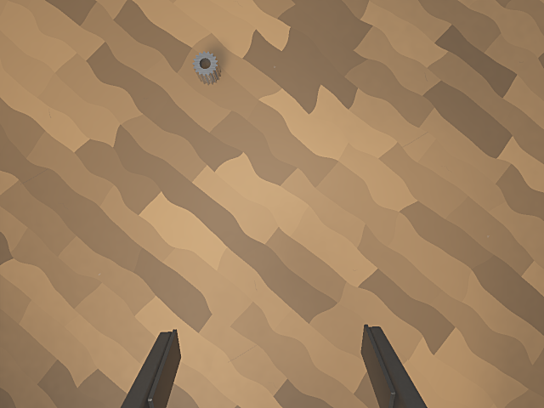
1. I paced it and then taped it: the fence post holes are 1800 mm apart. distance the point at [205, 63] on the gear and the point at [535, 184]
about 385 mm
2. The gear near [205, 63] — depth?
about 347 mm
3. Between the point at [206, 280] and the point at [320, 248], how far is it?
about 127 mm
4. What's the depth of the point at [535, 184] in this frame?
about 350 mm
